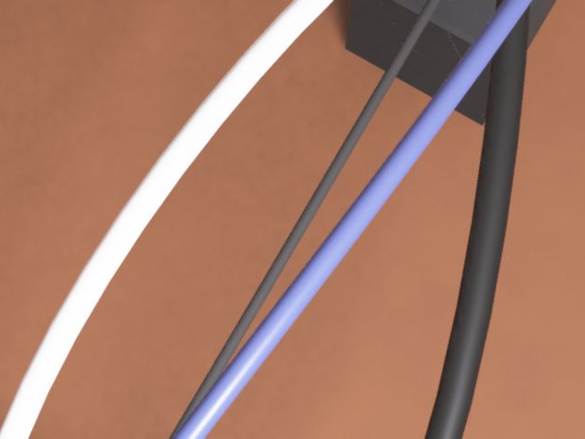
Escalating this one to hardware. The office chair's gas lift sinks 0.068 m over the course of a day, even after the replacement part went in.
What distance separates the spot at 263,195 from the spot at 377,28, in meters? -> 0.084 m
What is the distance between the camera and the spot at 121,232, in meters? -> 0.639 m
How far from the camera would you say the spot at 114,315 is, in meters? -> 0.834 m
